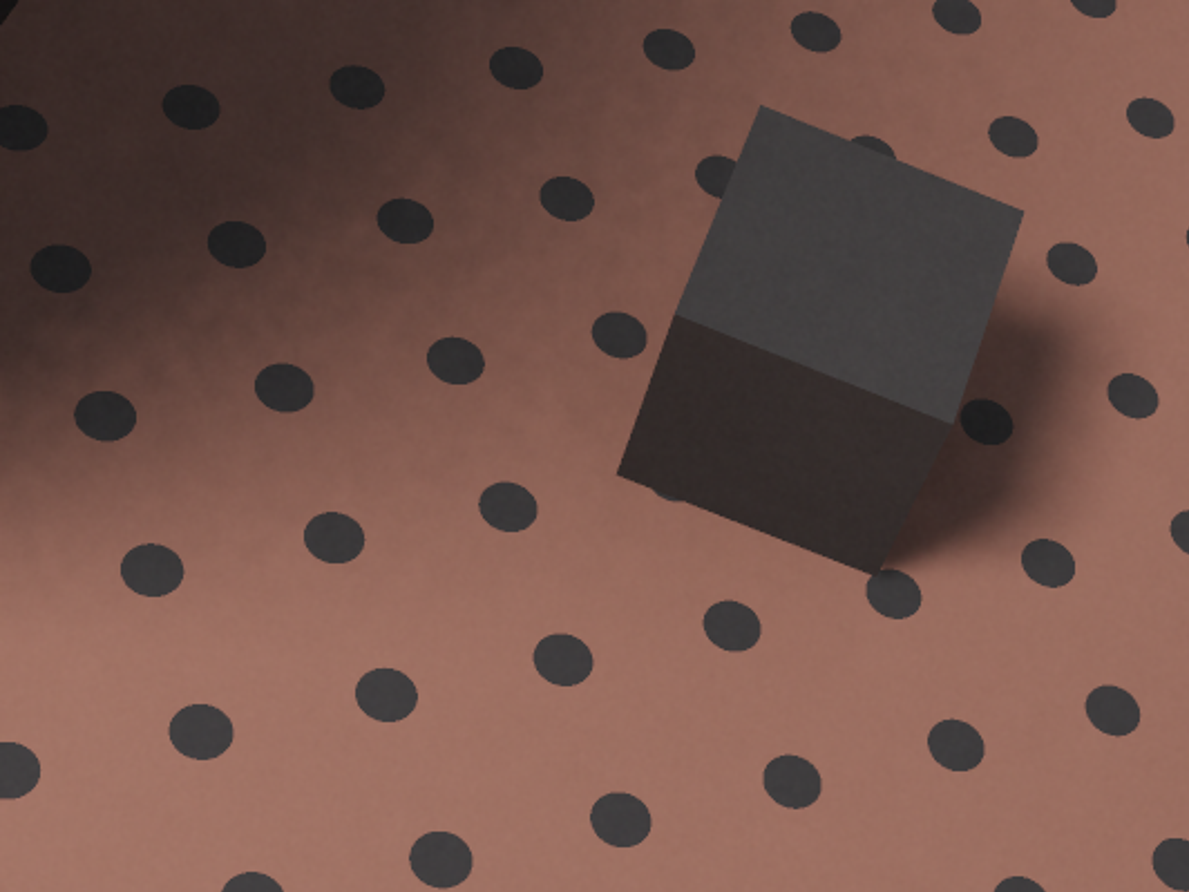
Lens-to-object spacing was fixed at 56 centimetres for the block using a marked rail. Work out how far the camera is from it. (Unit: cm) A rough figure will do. The camera is 56 centimetres from the block.
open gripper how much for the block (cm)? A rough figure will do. 5 centimetres
